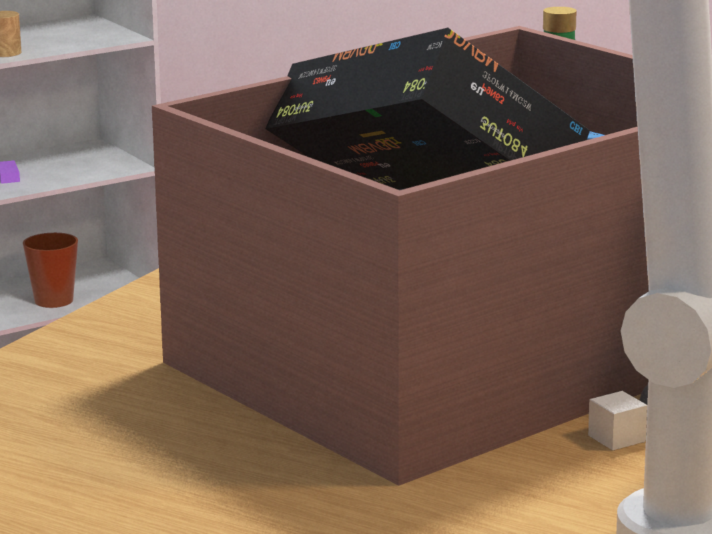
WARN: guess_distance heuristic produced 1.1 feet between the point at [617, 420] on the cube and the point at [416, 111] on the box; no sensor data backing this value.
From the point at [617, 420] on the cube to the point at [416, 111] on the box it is 0.9 feet.
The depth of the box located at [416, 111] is 5.1 feet.
